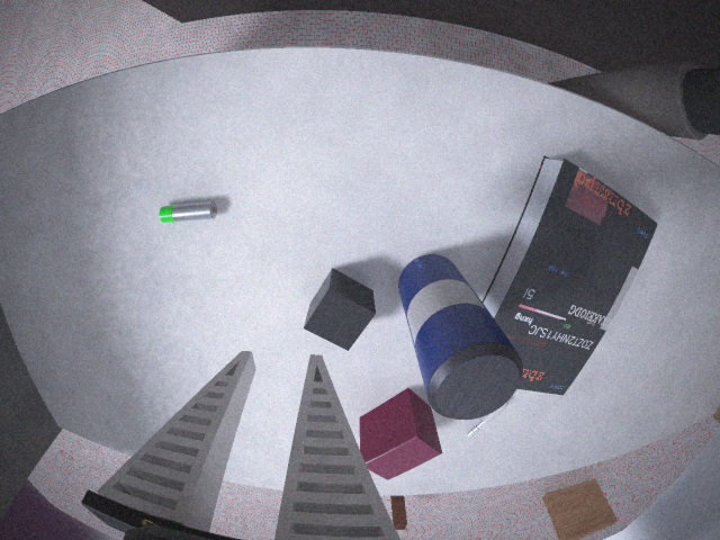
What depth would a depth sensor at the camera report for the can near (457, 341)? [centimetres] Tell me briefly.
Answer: 15.1 cm.
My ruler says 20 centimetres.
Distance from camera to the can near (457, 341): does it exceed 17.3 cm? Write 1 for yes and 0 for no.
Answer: 1
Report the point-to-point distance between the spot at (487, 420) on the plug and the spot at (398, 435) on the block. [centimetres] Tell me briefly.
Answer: 16.7 cm
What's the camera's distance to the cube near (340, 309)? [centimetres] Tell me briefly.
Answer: Depth: 31.3 cm.
